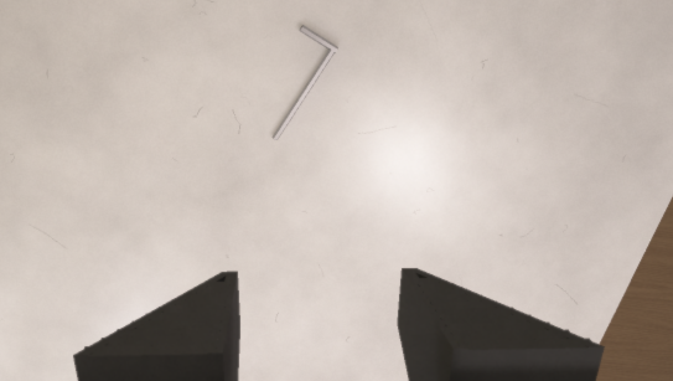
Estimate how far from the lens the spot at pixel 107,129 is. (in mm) 321 mm
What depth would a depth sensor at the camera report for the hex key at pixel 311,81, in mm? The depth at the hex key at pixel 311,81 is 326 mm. 326 mm
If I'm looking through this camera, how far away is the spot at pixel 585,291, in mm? 420 mm
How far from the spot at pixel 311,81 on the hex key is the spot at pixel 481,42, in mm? 91 mm
